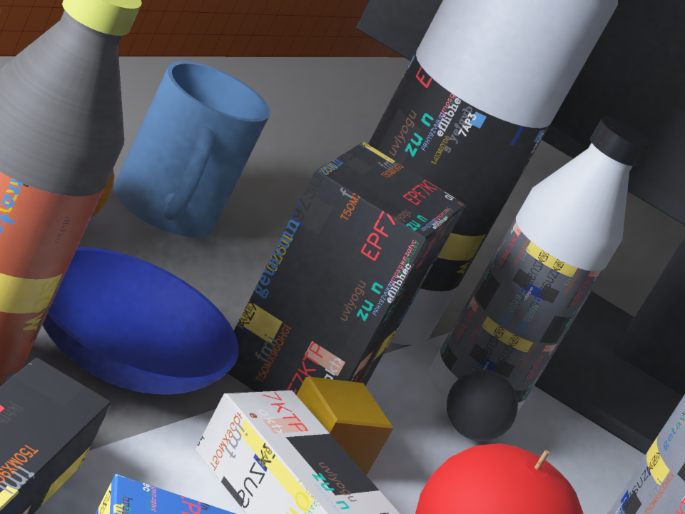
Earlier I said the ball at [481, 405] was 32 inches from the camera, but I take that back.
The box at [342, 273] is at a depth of 35.1 inches.
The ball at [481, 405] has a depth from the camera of 38 inches.
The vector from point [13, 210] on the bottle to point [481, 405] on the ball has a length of 12.8 inches.
